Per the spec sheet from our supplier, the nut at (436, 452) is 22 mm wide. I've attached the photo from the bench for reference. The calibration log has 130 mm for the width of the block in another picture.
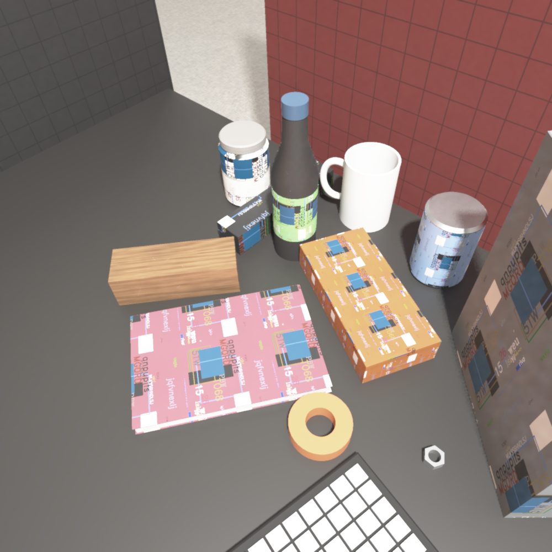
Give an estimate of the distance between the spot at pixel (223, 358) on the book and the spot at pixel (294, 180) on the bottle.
230 mm

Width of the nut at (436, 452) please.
22 mm

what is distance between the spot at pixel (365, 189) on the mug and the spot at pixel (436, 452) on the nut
344 mm

